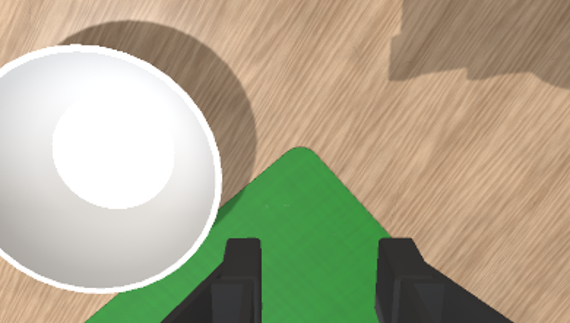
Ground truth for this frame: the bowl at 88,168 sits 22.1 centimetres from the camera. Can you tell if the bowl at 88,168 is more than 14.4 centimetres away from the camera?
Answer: yes
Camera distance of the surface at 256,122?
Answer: 22.1 centimetres
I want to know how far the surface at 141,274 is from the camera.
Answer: 20.9 centimetres
